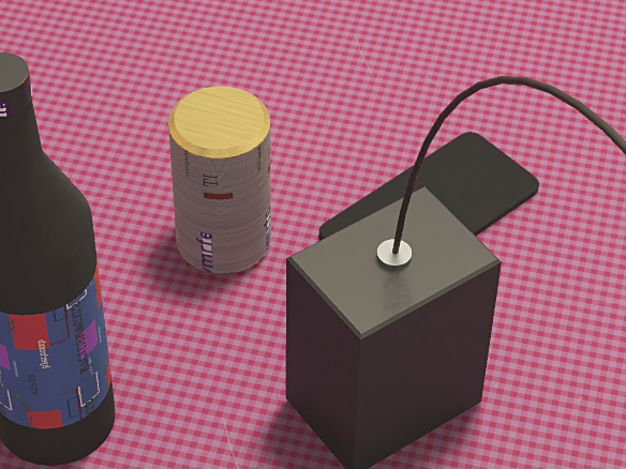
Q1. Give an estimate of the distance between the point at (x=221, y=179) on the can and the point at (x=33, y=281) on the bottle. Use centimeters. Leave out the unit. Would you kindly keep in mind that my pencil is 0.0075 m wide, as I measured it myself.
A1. 19.9

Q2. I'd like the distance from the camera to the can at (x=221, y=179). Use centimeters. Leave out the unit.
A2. 112.2

